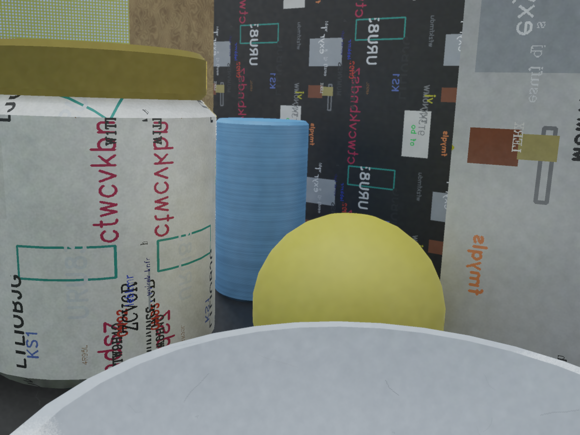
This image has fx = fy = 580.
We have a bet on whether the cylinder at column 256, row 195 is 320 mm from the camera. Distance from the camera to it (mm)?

242 mm

